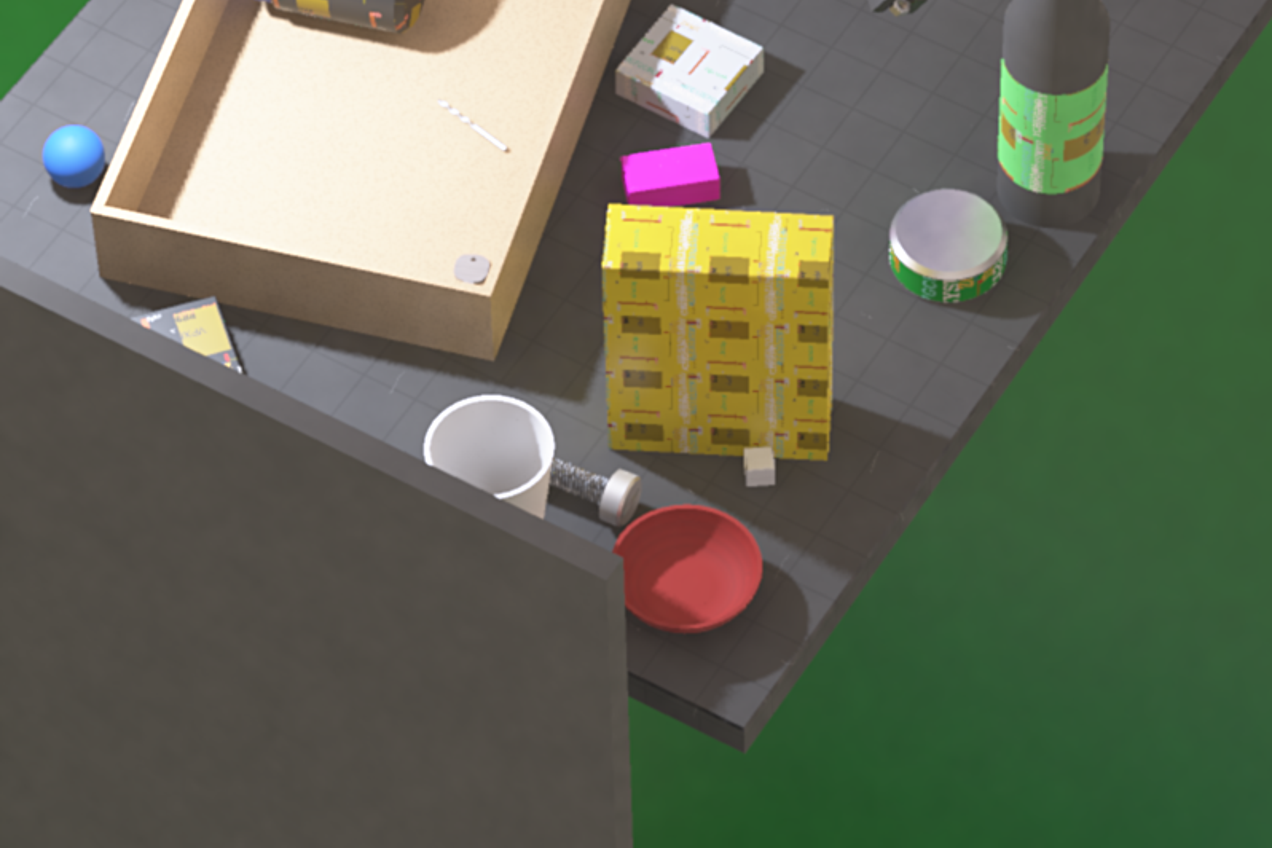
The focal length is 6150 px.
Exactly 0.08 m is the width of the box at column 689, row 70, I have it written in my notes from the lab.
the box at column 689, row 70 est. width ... 0.08 m
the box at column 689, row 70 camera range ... 4.14 m
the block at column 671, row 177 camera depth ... 4.08 m
